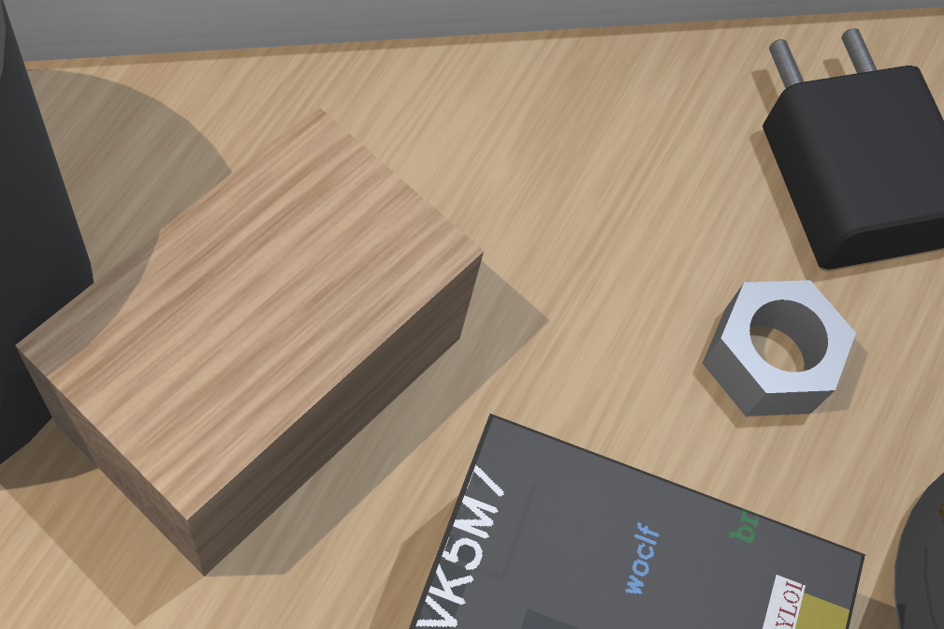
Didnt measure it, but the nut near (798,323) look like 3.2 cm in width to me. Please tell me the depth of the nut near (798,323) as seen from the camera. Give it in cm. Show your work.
Physical size ≈ 2.9 cm
Edges: (726, 392), (829, 303)
Size in pixels = √((829 − 726)² + (392 − 303)²) = 136 px
Focal length ≈ 1240 px
Distance = focal length × physical size / size in pixels = 1240 × 2.9 / 136 = 26.4 cm
